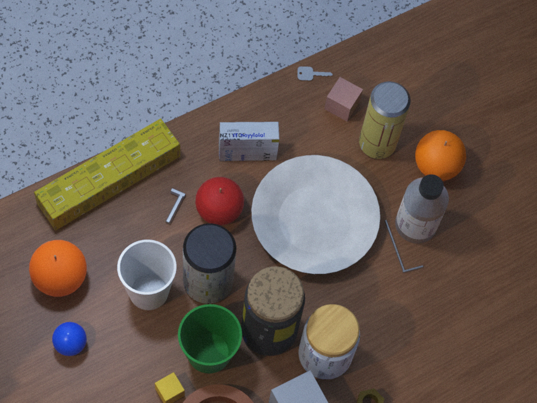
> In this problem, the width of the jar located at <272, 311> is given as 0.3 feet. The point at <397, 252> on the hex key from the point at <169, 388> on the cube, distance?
about 1.5 feet
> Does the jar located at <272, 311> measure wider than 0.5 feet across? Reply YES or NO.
NO
